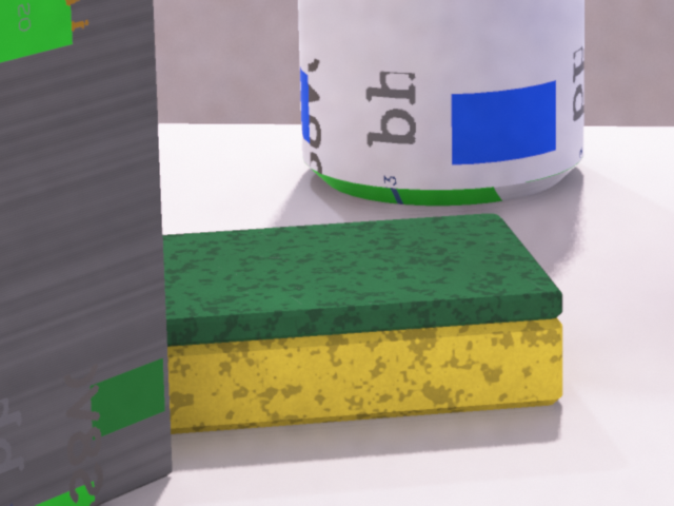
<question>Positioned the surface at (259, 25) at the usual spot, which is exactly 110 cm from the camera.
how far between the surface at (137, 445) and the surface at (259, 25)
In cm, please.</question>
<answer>59.5 cm.</answer>
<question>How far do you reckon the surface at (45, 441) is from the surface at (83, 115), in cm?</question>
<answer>5.6 cm.</answer>
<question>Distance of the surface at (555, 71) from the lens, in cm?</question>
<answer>69.5 cm.</answer>
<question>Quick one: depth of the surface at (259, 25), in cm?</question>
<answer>110 cm.</answer>
